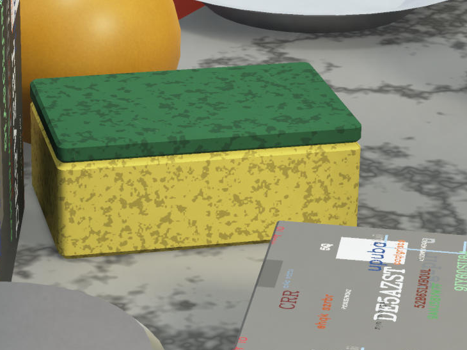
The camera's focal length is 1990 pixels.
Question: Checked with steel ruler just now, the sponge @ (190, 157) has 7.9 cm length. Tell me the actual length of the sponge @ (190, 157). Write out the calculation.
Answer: Actual span ≈ 7.9 cm (as stated)
No estimate is needed, so the answer is 7.9 cm.
